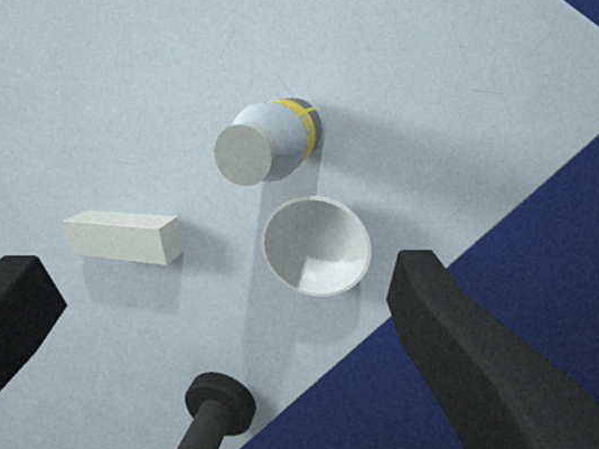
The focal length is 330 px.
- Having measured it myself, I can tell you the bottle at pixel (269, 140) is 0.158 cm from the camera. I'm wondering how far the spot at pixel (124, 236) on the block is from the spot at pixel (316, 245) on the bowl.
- About 0.182m
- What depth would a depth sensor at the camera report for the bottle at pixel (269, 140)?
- It looks closer to 0.158m, so I'd double-check that 0.158 cm.
